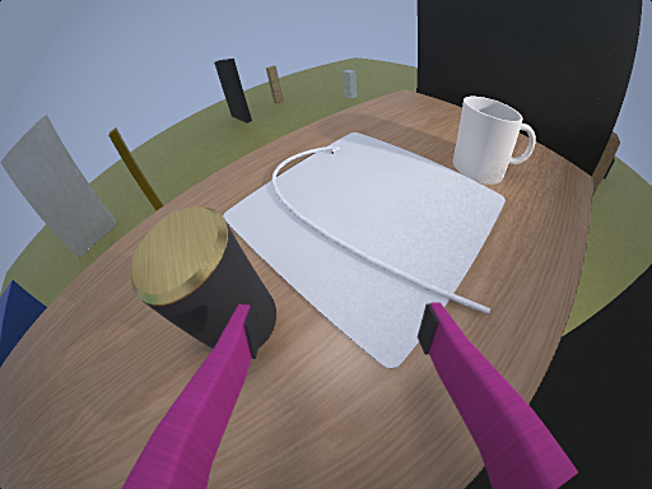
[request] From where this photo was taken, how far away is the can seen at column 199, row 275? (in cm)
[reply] 12 cm.
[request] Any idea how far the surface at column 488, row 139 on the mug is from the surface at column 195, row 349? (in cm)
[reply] 39 cm.
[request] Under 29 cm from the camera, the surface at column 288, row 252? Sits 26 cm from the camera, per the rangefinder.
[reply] Yes.
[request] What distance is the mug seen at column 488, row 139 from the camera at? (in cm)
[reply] 25 cm.
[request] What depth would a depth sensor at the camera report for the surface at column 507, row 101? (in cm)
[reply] 42 cm.
